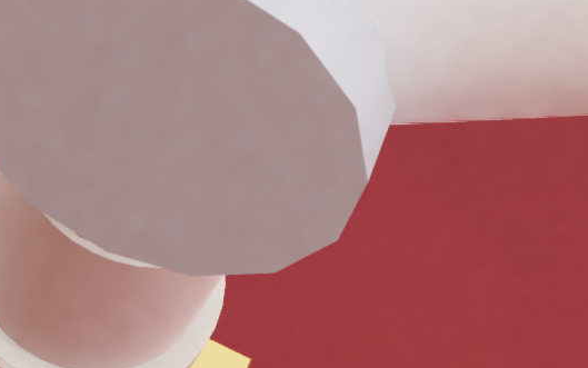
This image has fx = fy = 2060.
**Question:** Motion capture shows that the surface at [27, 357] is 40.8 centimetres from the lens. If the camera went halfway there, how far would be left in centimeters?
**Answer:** It works out to 20.4 centimetres.

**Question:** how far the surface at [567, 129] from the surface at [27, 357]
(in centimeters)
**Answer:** A string stretched from the surface at [567, 129] to the surface at [27, 357] would measure 31.3 centimetres.

